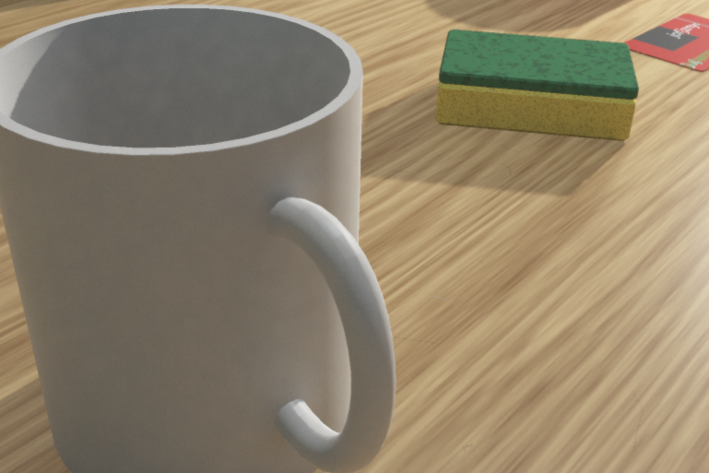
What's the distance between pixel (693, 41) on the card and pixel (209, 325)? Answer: 43.4 cm
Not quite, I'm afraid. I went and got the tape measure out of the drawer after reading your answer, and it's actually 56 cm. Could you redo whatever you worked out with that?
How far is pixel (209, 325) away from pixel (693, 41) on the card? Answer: 56 cm
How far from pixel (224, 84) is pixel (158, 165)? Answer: 11.6 cm
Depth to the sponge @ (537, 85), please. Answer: 54.6 cm
